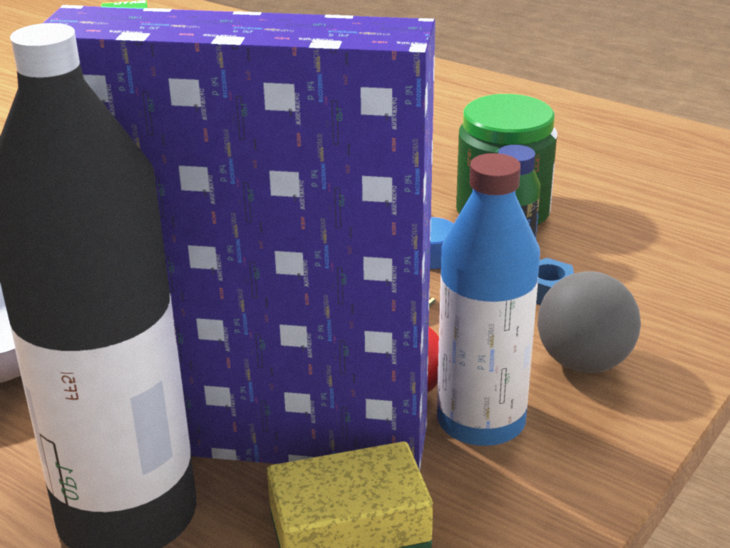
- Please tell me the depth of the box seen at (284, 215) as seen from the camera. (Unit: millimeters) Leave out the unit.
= 624
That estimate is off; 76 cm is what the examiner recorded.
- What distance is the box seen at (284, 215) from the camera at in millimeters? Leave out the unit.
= 760
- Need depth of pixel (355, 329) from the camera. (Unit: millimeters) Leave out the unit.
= 803
